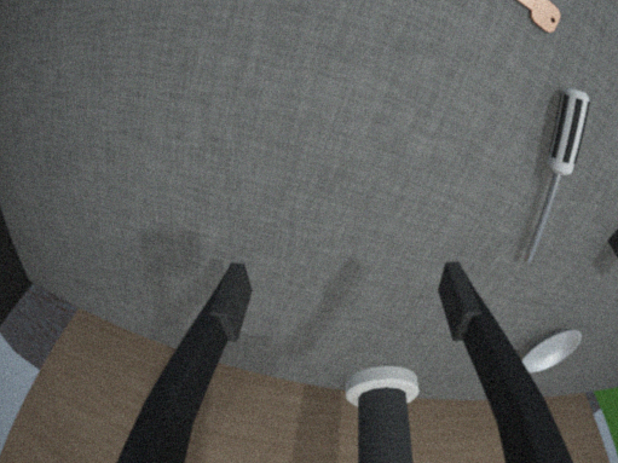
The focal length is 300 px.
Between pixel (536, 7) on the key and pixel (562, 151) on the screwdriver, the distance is 93 millimetres.
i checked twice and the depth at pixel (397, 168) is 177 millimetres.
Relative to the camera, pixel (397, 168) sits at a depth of 177 millimetres.
